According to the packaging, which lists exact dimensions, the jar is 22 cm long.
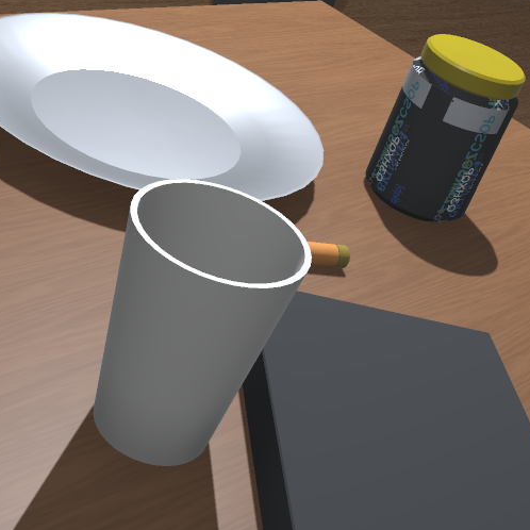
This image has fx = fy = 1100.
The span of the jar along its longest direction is 22 cm.
